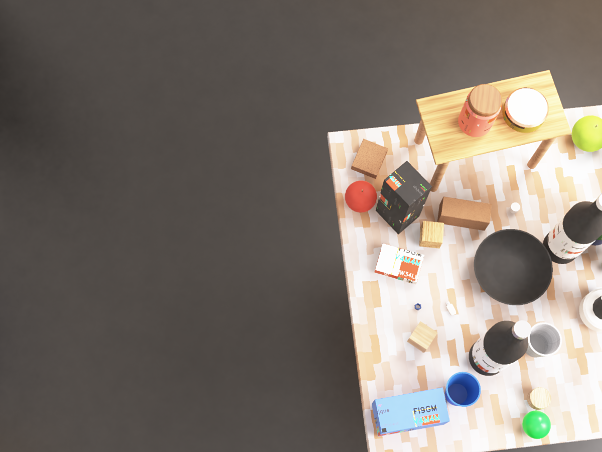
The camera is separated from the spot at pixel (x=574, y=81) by 2.75 m.
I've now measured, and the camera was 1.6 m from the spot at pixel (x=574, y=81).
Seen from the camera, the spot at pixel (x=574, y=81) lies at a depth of 1.6 m.
